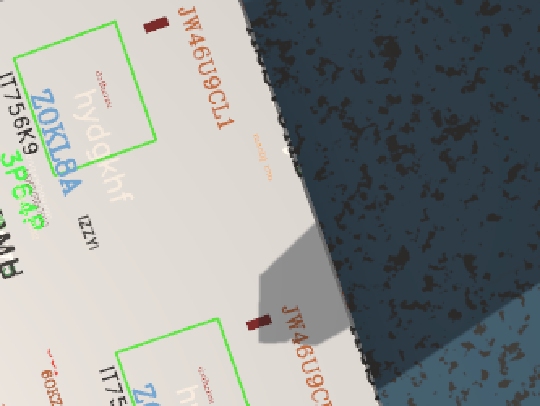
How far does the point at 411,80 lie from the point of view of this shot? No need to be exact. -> ~10 inches.
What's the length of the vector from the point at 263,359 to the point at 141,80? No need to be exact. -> ~2 inches.
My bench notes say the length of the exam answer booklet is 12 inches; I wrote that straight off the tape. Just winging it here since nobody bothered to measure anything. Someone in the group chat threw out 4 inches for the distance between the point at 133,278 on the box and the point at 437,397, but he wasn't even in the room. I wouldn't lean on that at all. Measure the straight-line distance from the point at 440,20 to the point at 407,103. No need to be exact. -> ~1 inch.
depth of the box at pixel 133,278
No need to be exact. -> ~6 inches.
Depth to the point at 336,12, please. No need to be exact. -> ~10 inches.
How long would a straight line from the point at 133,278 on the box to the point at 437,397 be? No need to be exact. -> ~6 inches.
